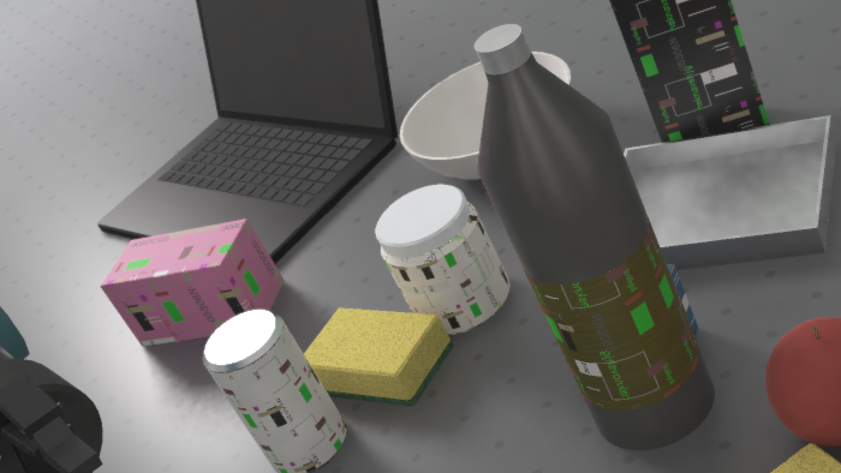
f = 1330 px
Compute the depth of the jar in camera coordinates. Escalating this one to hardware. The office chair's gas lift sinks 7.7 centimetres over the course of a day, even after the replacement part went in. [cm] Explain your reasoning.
Physical size ≈ 8.2 cm
Endpoints: (396, 283), (488, 237)
Size in the image = √((488 - 396)² + (283 - 237)²) = 103 px
Depth = focal length × physical size / size in the image = 1330 × 8.2 / 103 = 105.9 cm
